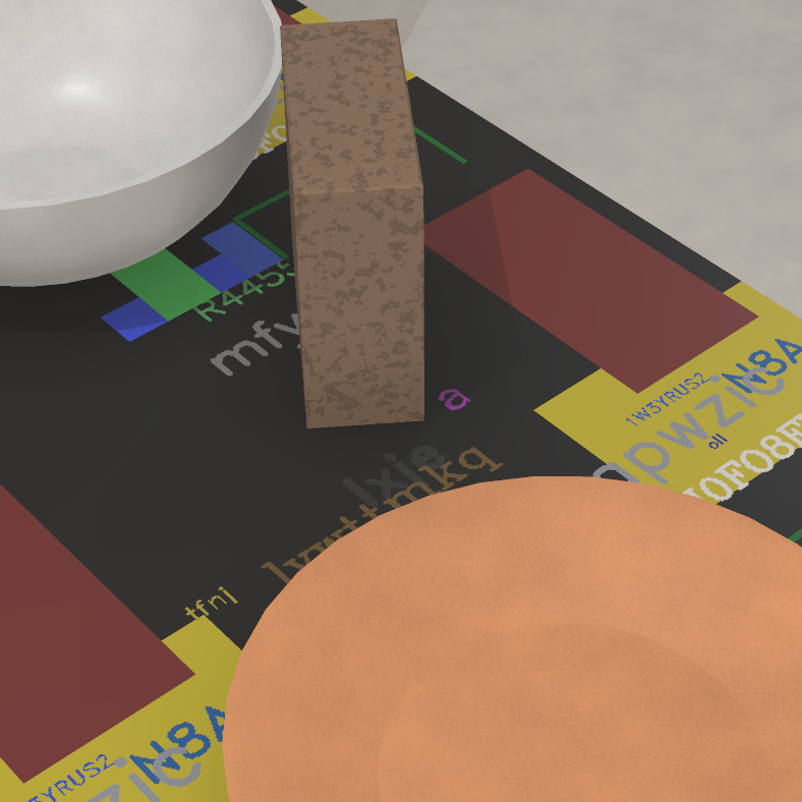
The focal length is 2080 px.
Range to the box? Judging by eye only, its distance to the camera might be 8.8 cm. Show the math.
True size ~ 3.6 cm
Endpoints: (291, 226), (422, 219)
Size in pixels = sqrt((422 - 291)**2 + (226 - 219)**2) = 131 px
Distance from the camera = focal length * true size / size in pixels = 2080 * 3.6 / 131 = 57.2 cm
